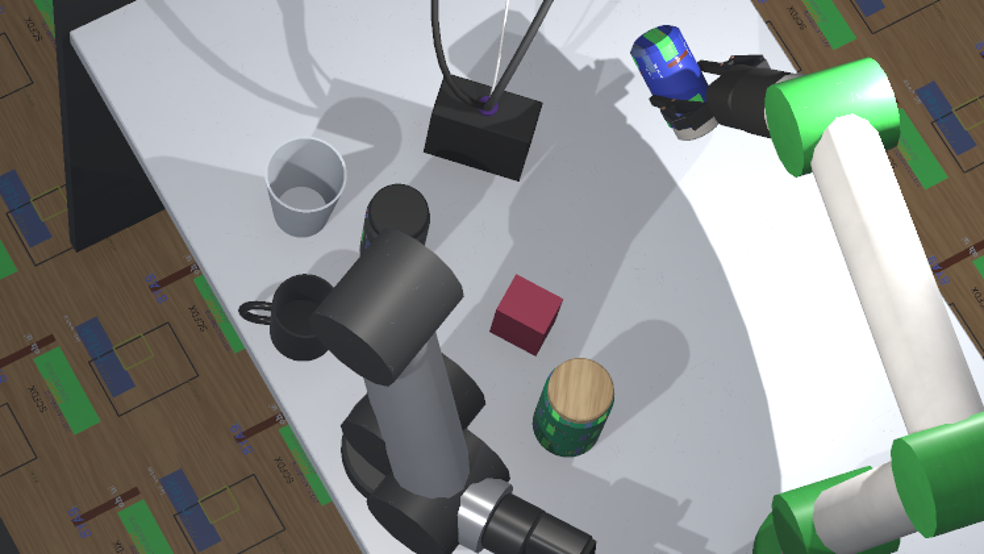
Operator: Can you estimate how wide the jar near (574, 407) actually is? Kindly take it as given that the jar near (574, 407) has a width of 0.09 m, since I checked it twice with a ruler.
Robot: 0.09 m
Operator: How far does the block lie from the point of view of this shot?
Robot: Approximately 4.1 m
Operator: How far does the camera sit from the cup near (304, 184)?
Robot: Approximately 4.23 m
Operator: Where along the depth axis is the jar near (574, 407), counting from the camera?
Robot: Approximately 3.99 m
